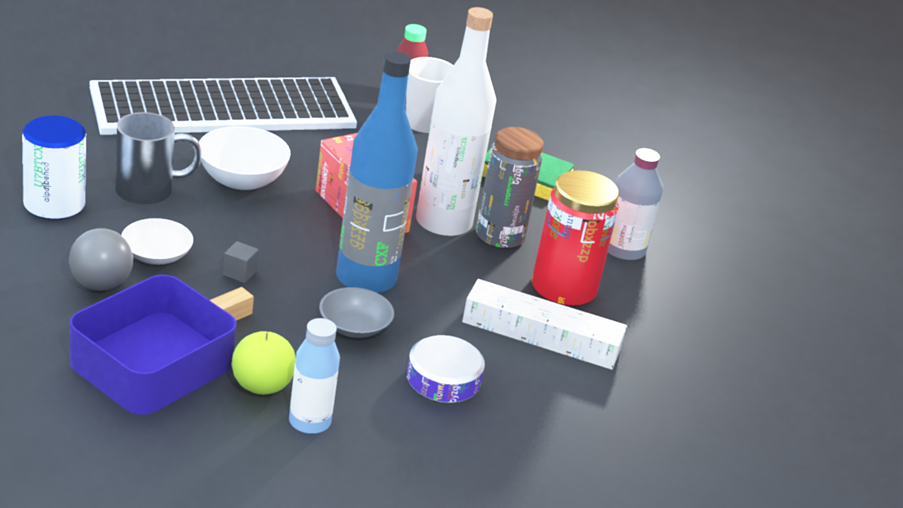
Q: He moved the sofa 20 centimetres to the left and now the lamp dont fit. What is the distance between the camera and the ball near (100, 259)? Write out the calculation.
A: True span: about 7.0 cm
Edge pixels: (69, 259), (132, 259)
Apparent span = 132 - 69 = 63 px
Focal length: about 1490 px
Distance = focal length * true span / apparent span = 1490 * 7.0 / 63 = 165.6 cm
